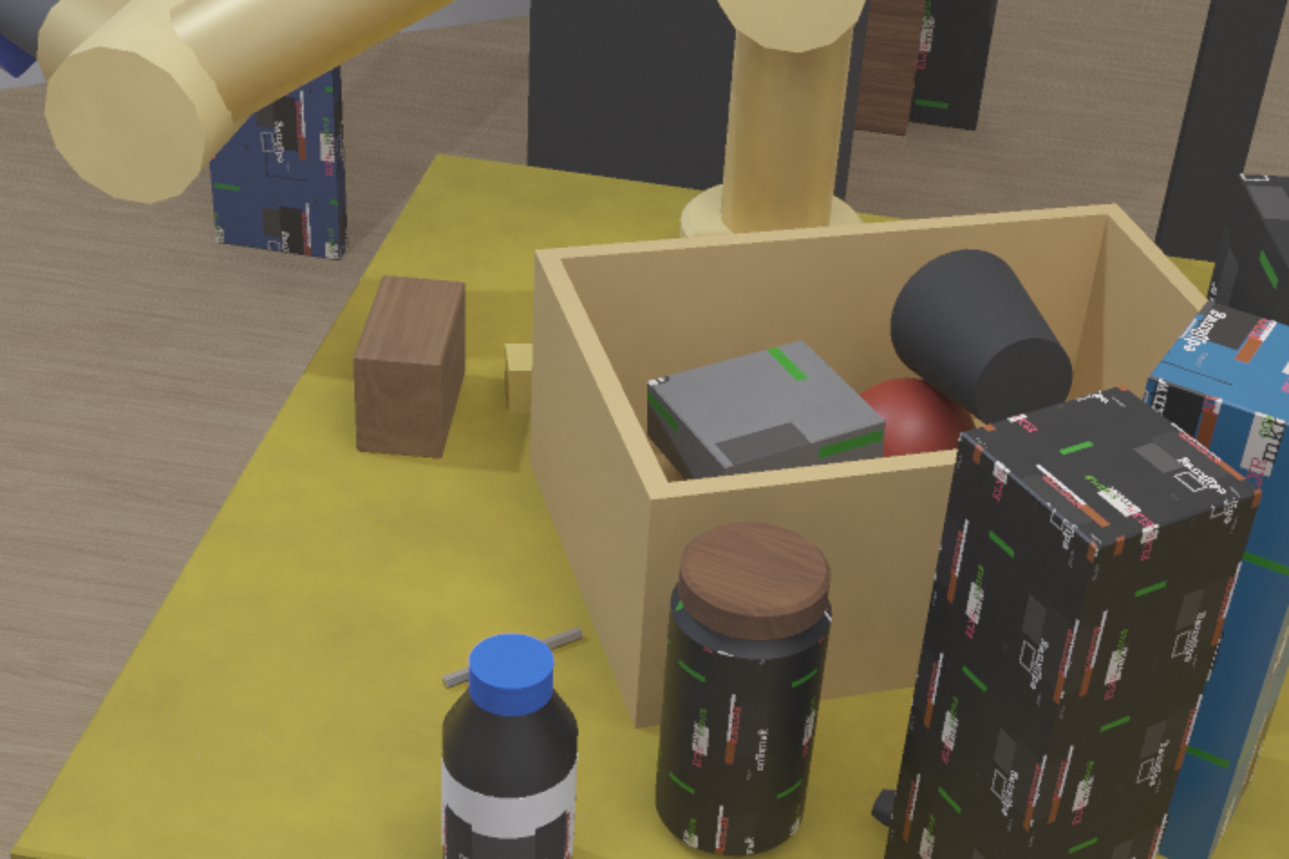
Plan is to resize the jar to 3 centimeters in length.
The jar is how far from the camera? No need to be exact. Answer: The depth is 73 centimeters.
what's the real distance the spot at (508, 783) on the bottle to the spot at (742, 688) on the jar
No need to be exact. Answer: ~9 centimeters
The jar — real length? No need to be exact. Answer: That's around 13 centimeters.
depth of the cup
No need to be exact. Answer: Roughly 88 centimeters from the viewpoint.
